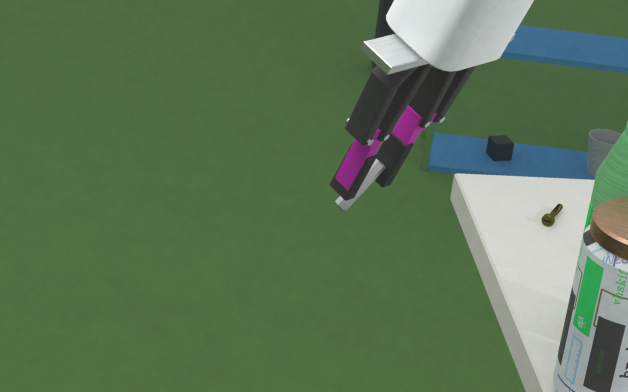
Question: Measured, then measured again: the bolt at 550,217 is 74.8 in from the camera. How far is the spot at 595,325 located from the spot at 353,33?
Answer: 144.7 in.

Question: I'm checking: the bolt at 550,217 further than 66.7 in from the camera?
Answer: Yep.

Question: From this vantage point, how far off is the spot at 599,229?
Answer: 58.2 in.

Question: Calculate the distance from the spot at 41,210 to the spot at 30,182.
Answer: 6 in.

